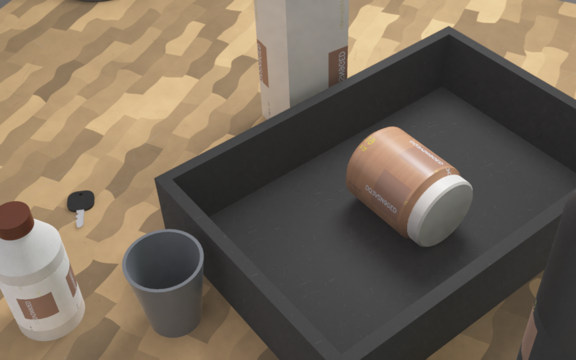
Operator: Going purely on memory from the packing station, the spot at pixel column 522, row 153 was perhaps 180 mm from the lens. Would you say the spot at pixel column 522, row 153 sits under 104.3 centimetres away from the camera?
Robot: Yes
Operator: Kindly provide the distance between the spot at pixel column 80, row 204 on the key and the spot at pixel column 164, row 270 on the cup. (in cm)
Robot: About 15.6 centimetres.
